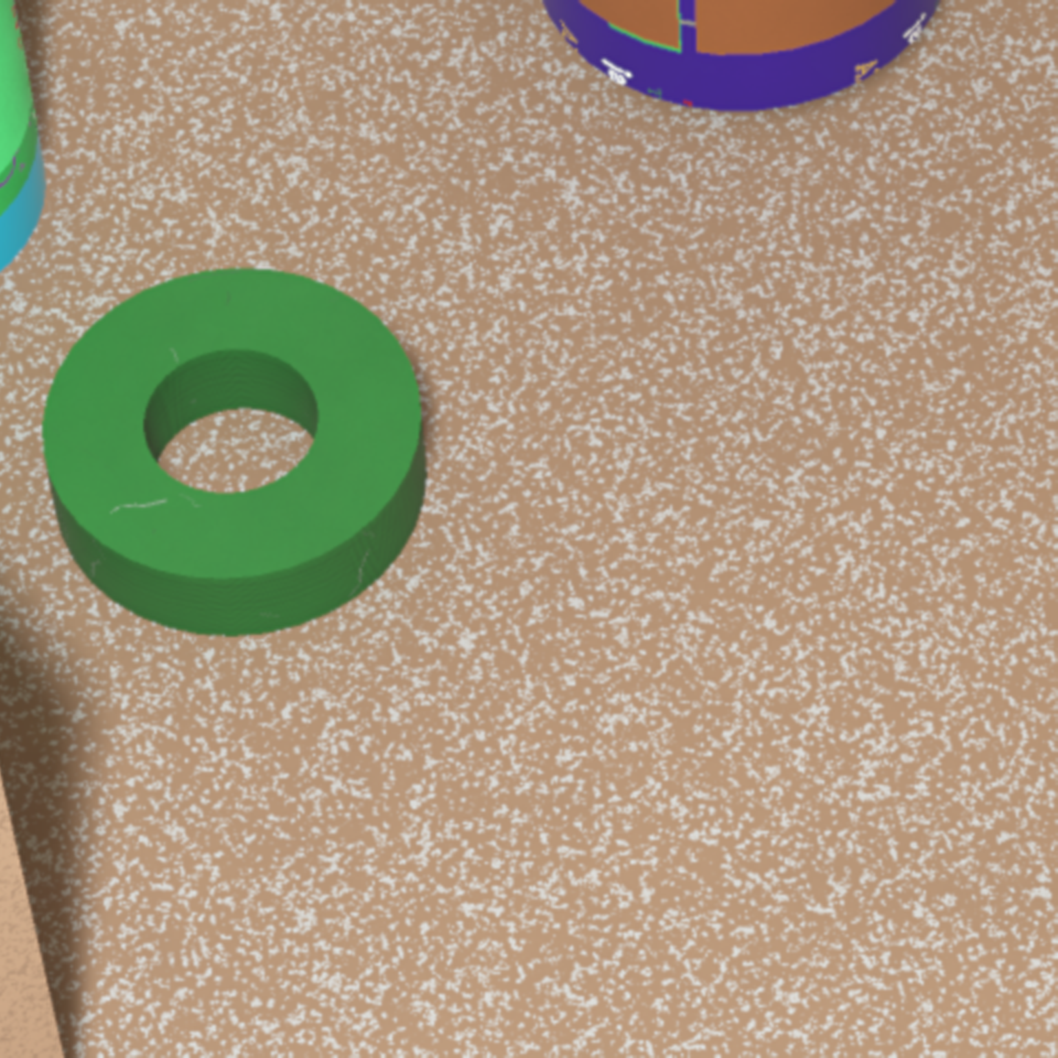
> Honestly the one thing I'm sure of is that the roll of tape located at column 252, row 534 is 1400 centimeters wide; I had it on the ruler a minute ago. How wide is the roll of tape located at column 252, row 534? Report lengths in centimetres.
That 1400 centimeters doesn't fit this picture. I'd estimate 6.8 centimeters.
